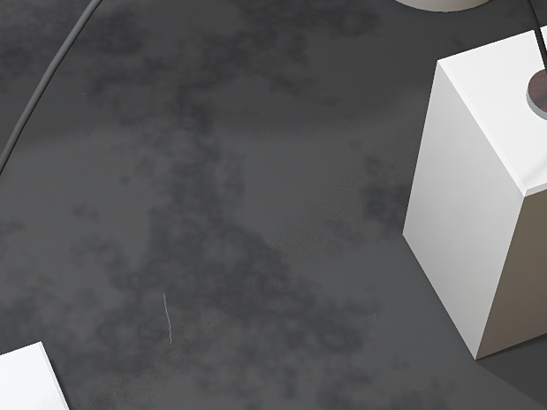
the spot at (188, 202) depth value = 34.7 inches.
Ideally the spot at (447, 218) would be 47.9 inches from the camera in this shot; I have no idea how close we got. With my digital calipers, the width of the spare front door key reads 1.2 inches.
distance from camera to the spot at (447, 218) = 31.7 inches.
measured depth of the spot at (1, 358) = 31 inches.
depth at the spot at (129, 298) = 33.2 inches.
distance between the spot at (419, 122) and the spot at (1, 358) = 11.1 inches.
